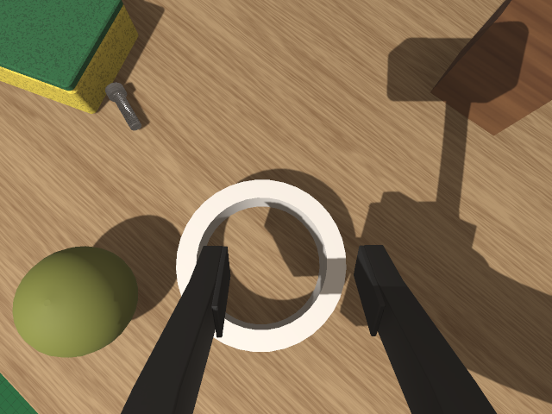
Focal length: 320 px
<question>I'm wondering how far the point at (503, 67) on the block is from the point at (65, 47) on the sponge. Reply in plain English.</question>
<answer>Measured point to point, the point at (65, 47) on the sponge and the point at (503, 67) on the block are 0.27 m apart.</answer>
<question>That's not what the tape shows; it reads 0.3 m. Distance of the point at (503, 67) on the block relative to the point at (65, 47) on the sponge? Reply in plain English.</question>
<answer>The segment joining the point at (65, 47) on the sponge and the point at (503, 67) on the block has a length of 0.3 m.</answer>
